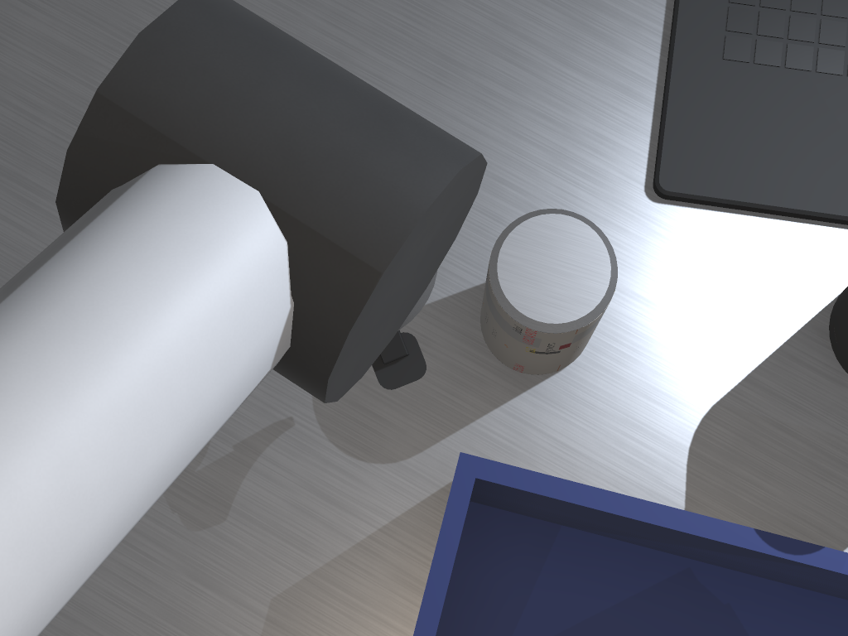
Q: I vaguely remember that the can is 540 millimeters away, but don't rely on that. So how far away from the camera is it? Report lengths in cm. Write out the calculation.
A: Physical size ≈ 6.3 cm
Edge pixels: (489, 261), (598, 320)
Size in the image = √((598 - 489)² + (320 - 261)²) = 124 px
Focal length ≈ 1390 px
Distance = focal length × physical size / size in the image = 1390 × 6.3 / 124 = 70.6 cm
